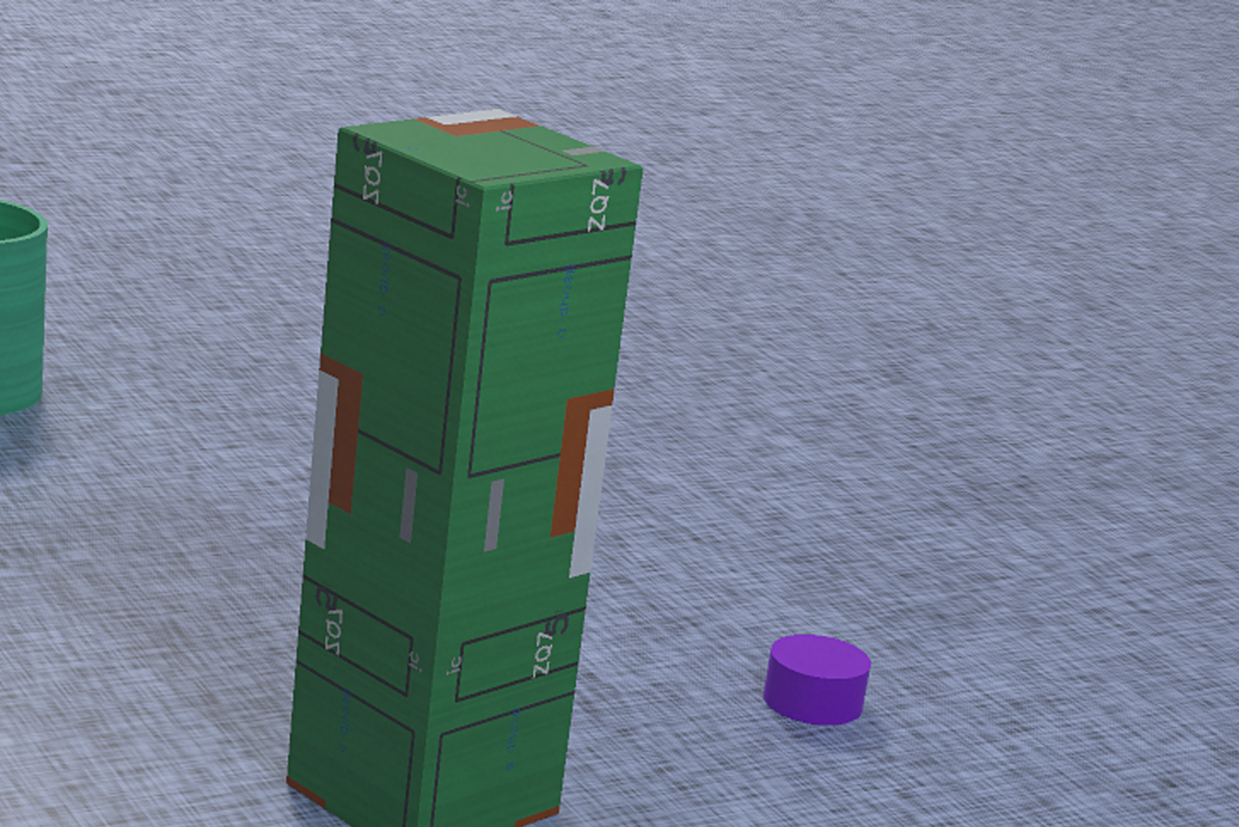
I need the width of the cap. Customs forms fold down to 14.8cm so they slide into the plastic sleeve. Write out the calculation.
Depth ≈ 102.3 cm
Edge pixels: (767, 671), (866, 688)
Size in the image = √((866 − 767)² + (688 − 671)²) = 100 px
Focal length ≈ 2770 px
True size = depth × size in the image / focal length = 102.3 × 100 / 2770 = 3.7 cm
